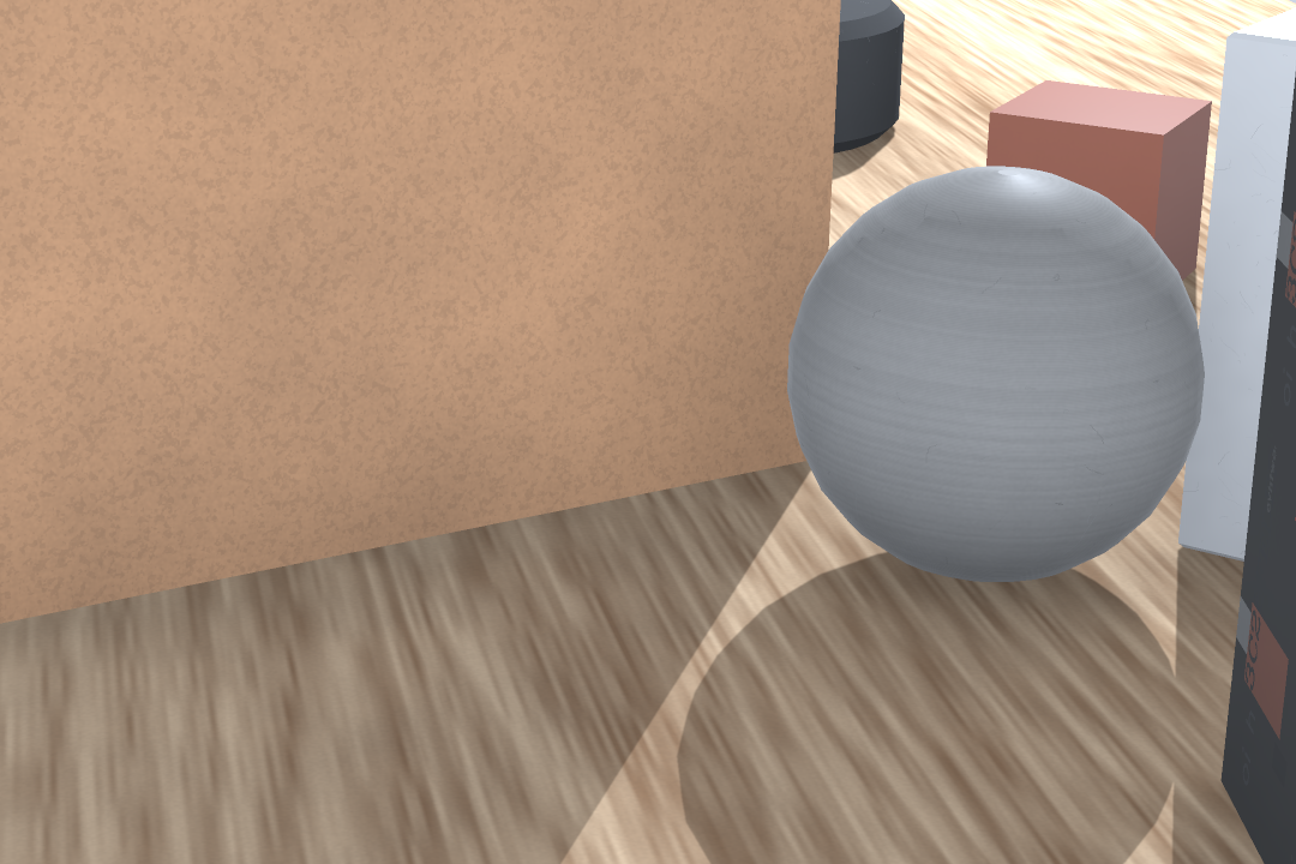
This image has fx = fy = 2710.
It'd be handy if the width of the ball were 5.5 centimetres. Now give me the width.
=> 6.5 centimetres.
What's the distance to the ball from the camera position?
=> 40.4 centimetres.
